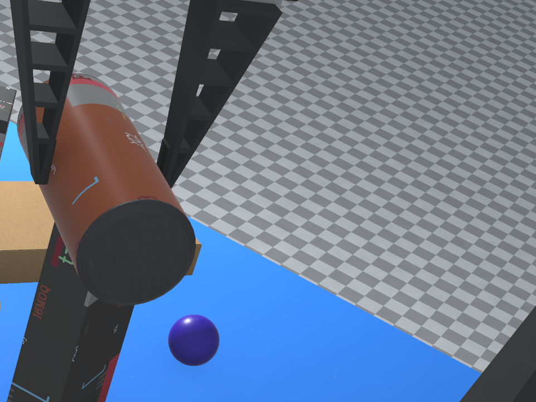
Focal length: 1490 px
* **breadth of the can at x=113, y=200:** 5.1 centimeters.
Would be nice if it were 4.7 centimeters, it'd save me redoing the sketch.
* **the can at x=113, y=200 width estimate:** 5.1 centimeters.
